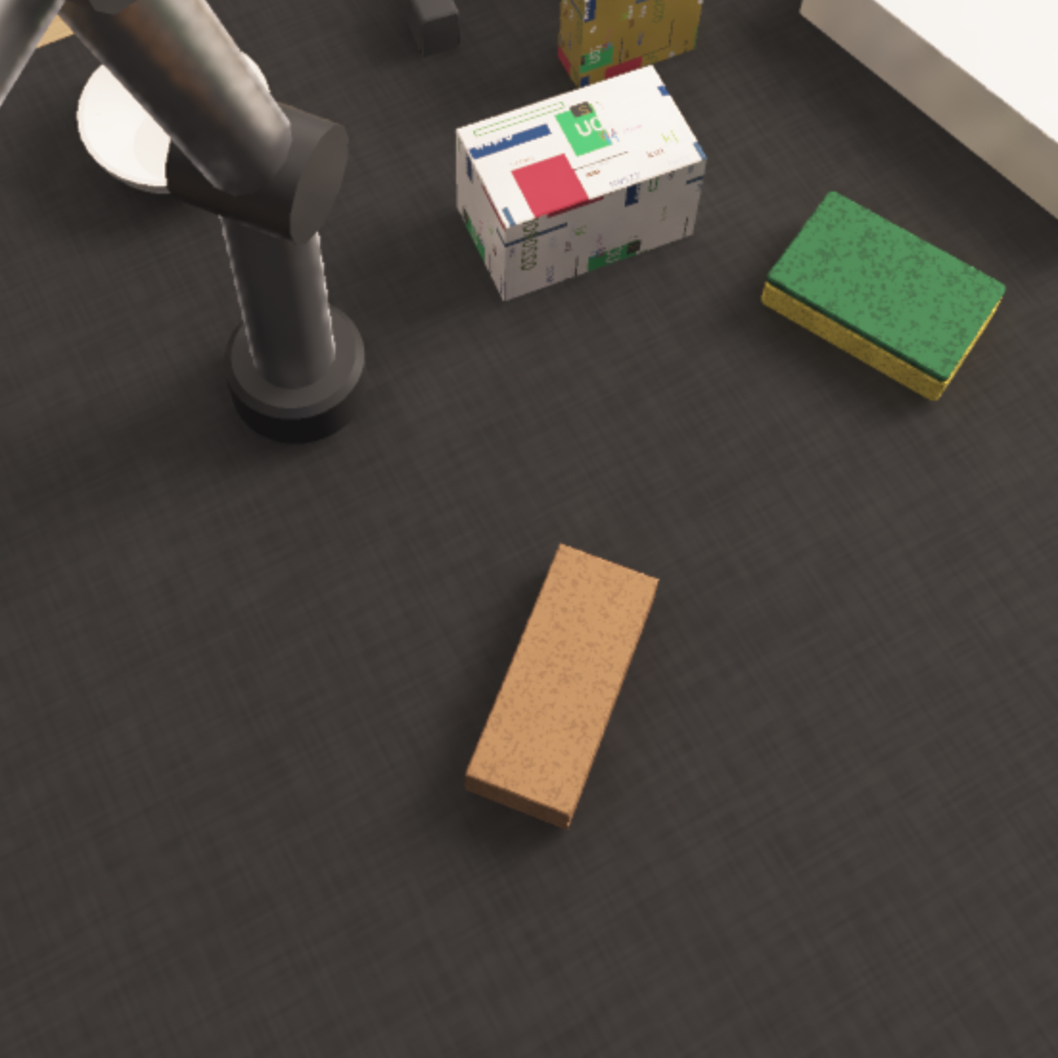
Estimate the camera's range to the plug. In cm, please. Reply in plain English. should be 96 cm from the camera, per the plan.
97.9 cm.
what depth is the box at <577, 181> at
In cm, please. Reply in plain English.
It's about 87.4 cm away.
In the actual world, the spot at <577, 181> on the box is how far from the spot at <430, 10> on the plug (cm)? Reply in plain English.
It comes to 17 cm.
